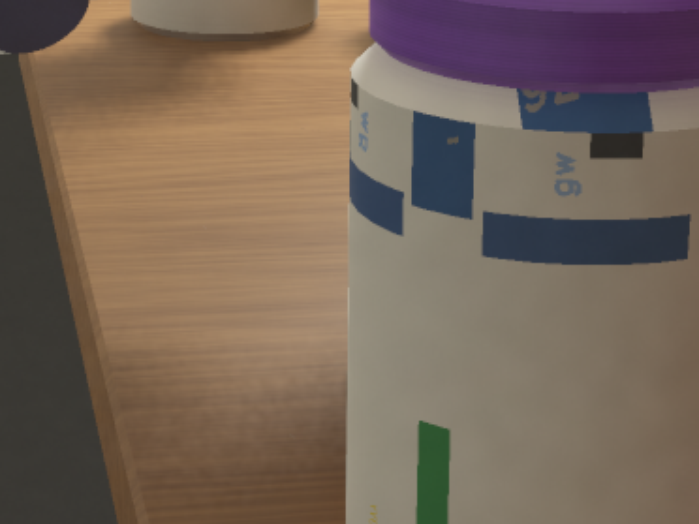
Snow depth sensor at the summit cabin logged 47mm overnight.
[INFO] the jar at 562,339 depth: 349mm
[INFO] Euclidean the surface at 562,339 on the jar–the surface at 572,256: 14mm
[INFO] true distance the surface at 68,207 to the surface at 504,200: 379mm
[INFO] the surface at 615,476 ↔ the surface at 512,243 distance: 43mm
